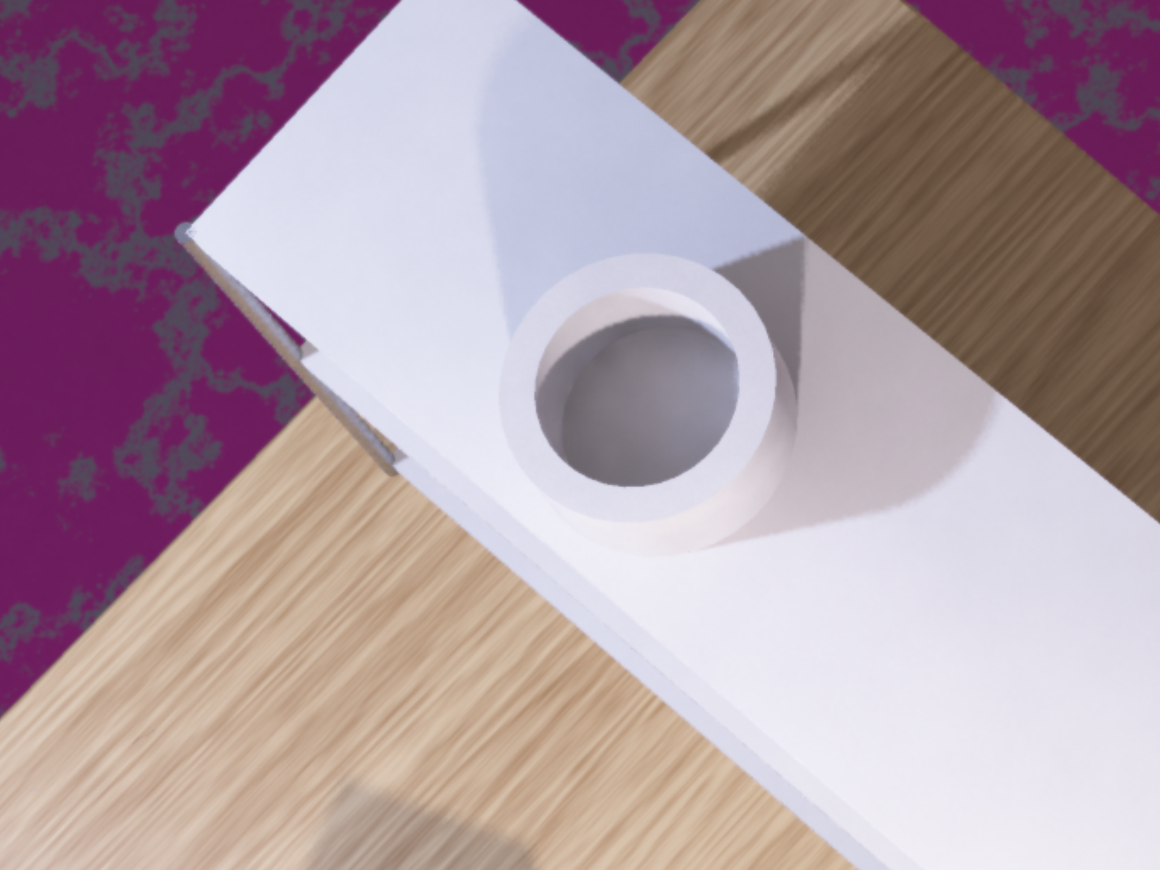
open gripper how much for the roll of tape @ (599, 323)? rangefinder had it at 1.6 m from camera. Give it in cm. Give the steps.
Distance = 160.0 cm (your figure)
Opposite edges: (527, 473), (770, 337)
Size in pixels = √((770 - 527)² + (473 - 337)²) = 278 px
Focal length ≈ 4720 px
Physical size = distance · size in pixels / focal length = 160.0 · 278 / 4720 = 9.4 cm
